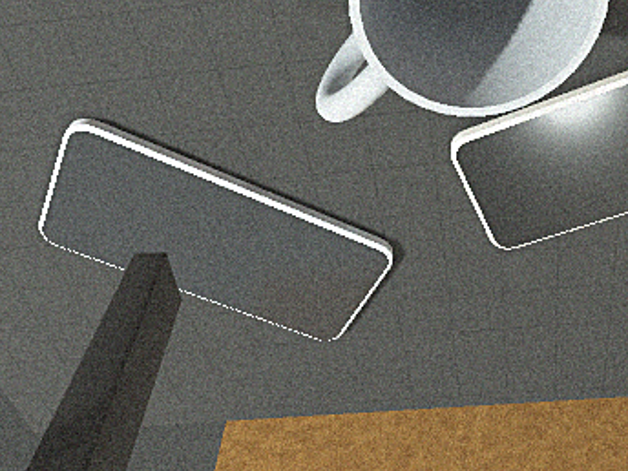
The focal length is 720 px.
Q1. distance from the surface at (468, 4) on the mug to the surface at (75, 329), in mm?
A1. My estimate is 283mm.

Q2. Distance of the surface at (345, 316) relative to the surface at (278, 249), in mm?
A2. It's about 56mm.

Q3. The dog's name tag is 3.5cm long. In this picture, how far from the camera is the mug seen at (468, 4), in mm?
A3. 273mm from the camera.

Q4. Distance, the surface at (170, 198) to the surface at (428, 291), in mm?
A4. Close to 138mm.

